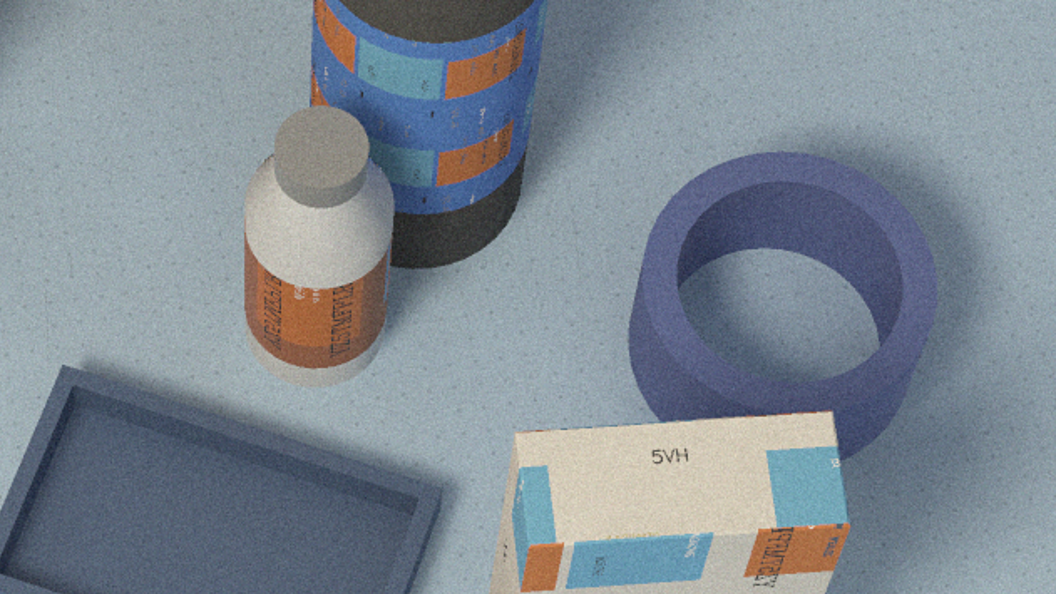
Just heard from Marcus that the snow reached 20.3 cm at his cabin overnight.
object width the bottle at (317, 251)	4.7 cm
